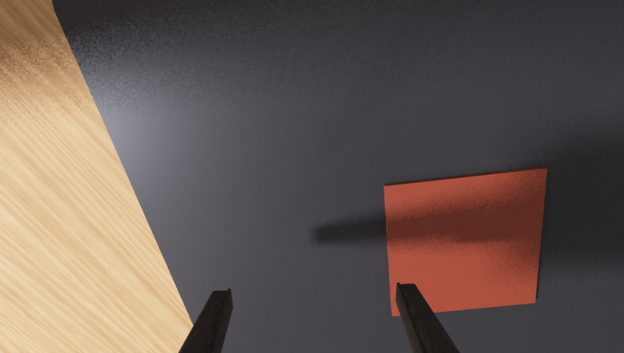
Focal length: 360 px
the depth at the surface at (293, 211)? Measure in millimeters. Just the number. 165
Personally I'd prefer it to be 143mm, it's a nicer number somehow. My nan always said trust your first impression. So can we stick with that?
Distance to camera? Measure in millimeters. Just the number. 165
